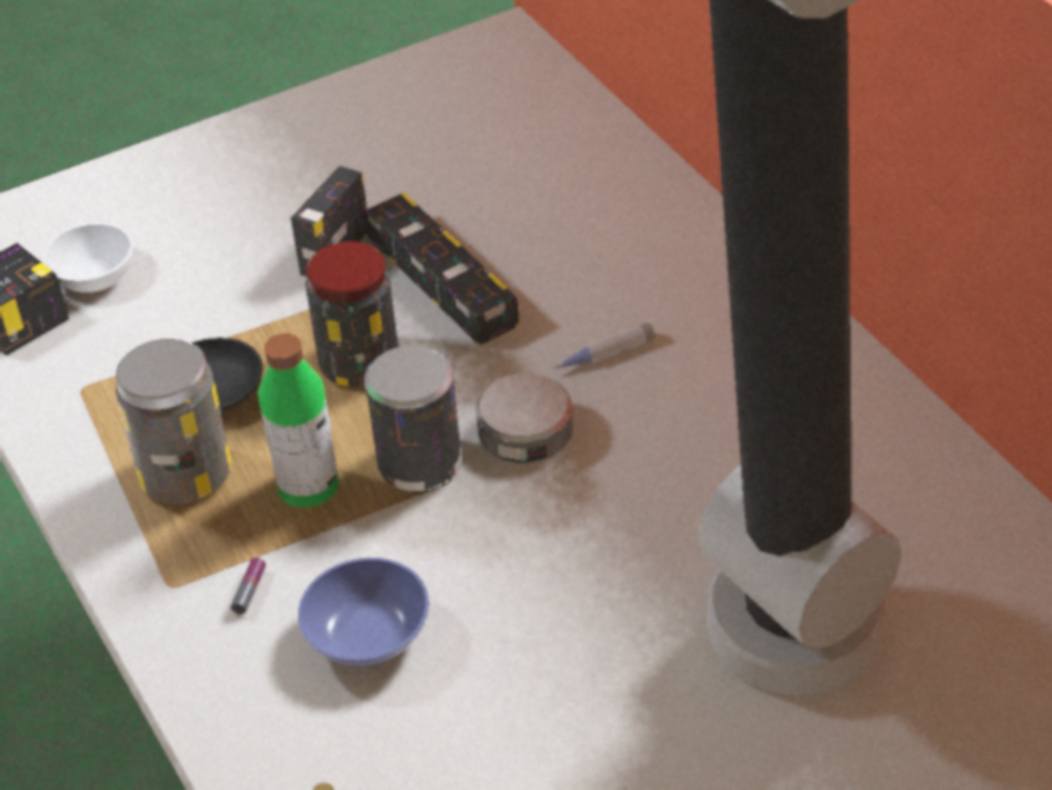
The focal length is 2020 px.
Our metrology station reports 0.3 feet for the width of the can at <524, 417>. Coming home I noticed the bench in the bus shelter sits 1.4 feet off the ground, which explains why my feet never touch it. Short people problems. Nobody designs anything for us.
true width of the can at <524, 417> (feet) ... 0.3
